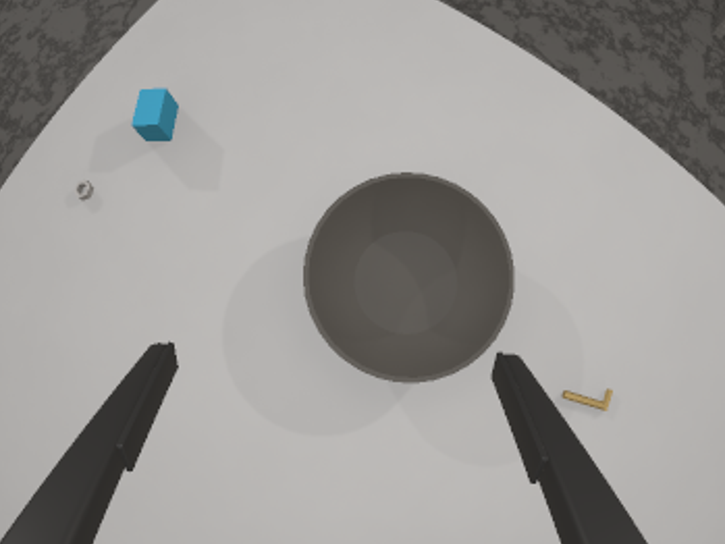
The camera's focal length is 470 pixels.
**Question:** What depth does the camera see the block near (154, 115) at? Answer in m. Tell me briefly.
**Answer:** It's roughly 0.289 metres from the lens.

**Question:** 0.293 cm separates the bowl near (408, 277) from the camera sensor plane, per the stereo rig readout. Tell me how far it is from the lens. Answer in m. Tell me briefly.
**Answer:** Roughly 0.293 metres. The 0.293 cm figure must have the wrong number or unit.

